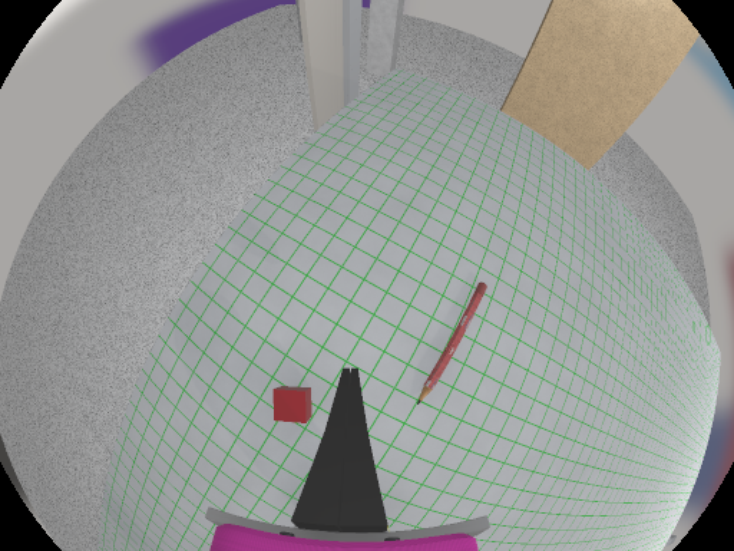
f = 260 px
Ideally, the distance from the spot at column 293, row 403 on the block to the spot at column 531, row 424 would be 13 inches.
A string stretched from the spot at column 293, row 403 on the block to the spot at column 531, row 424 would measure 9 inches.
